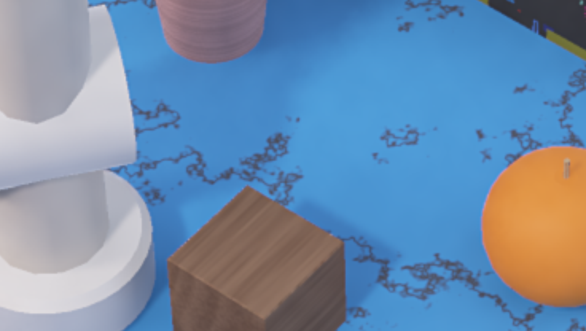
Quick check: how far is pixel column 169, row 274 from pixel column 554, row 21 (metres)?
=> 0.24 metres
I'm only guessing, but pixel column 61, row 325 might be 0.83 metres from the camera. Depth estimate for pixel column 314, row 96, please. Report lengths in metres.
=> 1.43 metres
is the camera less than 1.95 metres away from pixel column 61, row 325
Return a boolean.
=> true
